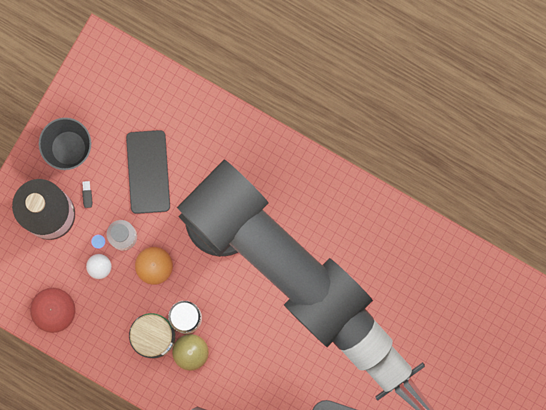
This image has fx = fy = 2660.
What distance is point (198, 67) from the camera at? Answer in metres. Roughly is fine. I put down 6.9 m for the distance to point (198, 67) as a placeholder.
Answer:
5.5 m.
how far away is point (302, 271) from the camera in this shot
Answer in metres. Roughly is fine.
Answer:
4.1 m.
